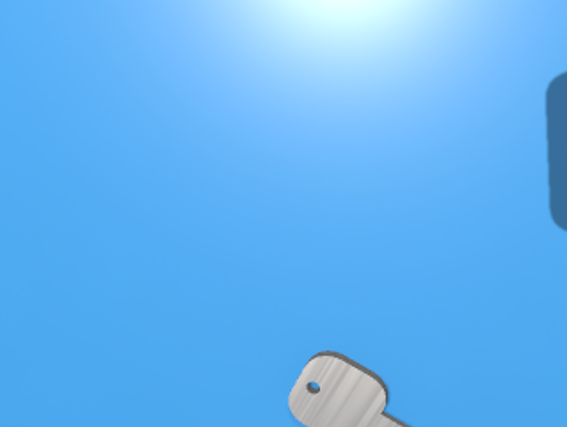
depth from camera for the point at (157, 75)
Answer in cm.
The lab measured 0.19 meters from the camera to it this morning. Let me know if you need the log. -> 19 cm
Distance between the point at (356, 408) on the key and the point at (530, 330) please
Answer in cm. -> 6.1 cm
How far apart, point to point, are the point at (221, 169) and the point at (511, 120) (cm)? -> 8.5 cm
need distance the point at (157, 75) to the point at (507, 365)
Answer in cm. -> 13.6 cm
